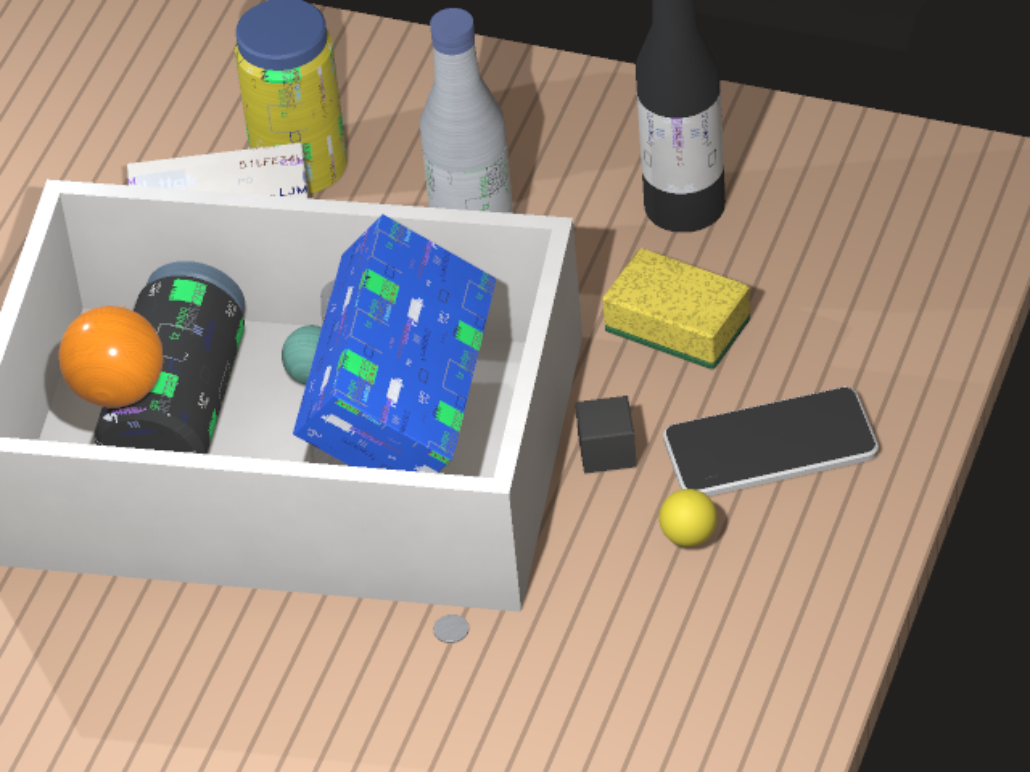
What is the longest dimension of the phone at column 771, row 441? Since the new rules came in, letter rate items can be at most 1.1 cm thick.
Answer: Roughly 14 cm
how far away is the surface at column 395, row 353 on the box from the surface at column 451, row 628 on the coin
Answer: Roughly 19 cm
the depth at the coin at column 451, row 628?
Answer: Roughly 292 cm
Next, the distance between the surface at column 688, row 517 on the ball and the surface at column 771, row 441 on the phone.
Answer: Roughly 11 cm
